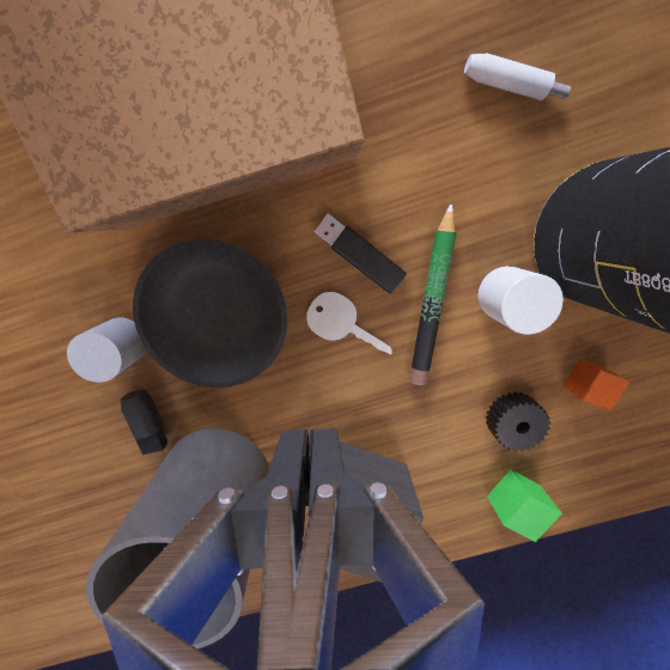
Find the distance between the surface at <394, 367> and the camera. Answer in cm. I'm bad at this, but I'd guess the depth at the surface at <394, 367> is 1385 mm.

about 22.9 cm

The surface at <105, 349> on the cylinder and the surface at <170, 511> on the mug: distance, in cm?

about 8.6 cm

